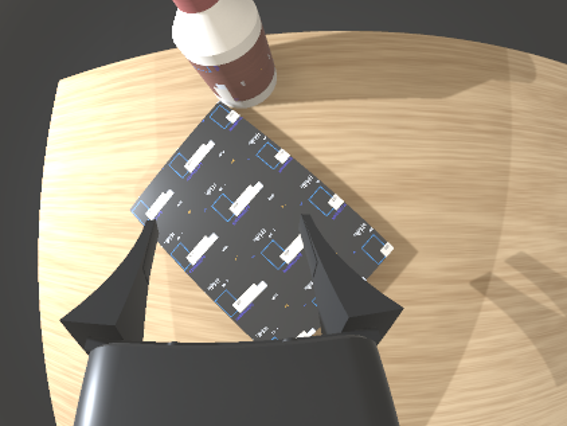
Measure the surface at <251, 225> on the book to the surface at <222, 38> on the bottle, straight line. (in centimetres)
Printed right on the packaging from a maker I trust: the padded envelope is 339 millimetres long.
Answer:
About 13.8 centimetres, straight-line.
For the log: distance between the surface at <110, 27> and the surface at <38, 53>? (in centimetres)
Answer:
Around 71.6 centimetres.
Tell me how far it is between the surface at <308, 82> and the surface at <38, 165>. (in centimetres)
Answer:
Roughly 176.8 centimetres.
